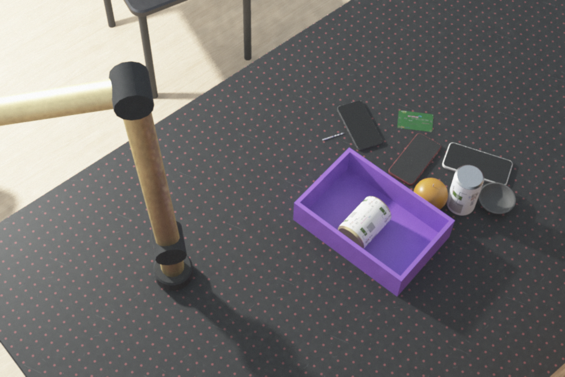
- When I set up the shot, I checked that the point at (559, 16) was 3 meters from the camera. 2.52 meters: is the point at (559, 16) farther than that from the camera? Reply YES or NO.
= YES
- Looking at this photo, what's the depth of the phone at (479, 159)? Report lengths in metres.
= 2.7
